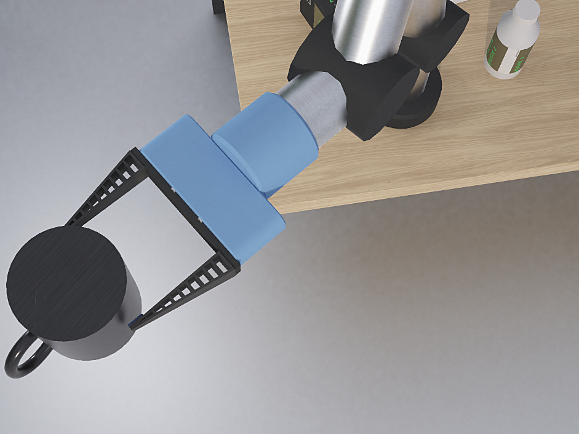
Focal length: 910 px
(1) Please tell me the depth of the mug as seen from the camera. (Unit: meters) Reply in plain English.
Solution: 0.673 m or so.
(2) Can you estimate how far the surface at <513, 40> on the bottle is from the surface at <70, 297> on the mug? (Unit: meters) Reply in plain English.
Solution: Just about 0.671 m.
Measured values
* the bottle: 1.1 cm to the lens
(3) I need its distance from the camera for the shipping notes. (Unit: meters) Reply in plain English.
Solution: Roughly 1.1 m. The 1.1 cm figure must have the wrong number or unit.
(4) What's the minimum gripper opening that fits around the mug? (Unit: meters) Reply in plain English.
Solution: Around 0.091 m across.
